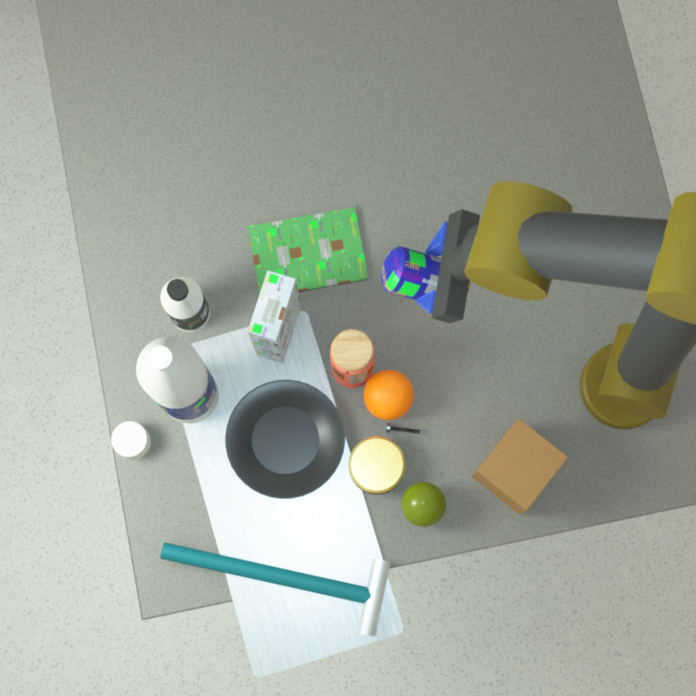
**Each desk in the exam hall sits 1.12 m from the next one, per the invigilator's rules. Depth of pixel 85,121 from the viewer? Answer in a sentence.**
Relative to the camera, pixel 85,121 sits at a depth of 2.08 m.

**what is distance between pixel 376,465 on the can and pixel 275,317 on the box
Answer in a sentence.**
The vector from pixel 376,465 on the can to pixel 275,317 on the box has a length of 0.28 m.

